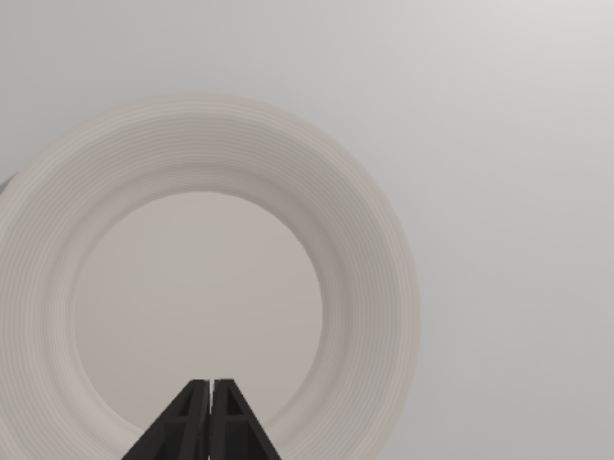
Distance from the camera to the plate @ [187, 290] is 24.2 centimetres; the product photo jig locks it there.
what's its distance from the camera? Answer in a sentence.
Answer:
You said it's 24.2 centimetres.
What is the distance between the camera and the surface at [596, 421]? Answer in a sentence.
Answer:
The depth is 28.7 centimetres.
